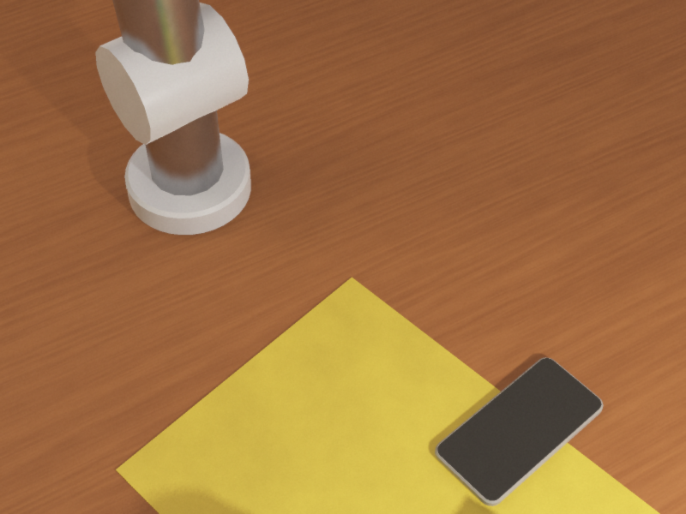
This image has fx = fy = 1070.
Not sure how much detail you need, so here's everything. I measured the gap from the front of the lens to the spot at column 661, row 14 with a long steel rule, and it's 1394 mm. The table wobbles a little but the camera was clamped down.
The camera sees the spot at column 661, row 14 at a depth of 1394 mm.
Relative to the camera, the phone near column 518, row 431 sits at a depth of 997 mm.
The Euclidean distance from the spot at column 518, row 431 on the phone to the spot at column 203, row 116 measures 434 mm.
